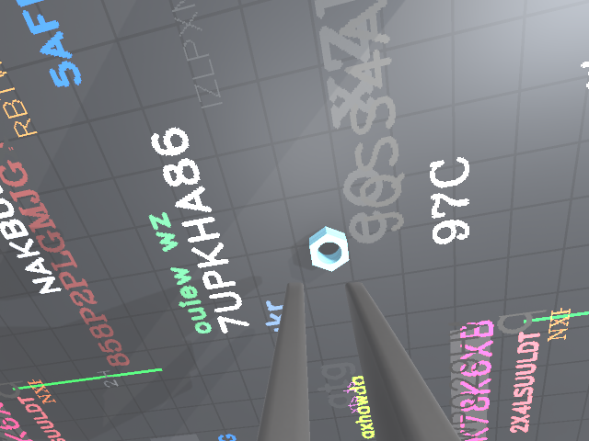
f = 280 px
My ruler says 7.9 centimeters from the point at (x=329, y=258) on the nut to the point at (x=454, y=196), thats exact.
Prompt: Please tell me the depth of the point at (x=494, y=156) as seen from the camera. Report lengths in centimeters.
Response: 14.7 centimeters

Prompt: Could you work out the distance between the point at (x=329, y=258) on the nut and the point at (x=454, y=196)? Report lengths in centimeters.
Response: 7.9 centimeters

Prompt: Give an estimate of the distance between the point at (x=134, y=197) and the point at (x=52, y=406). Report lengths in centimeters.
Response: 21.2 centimeters

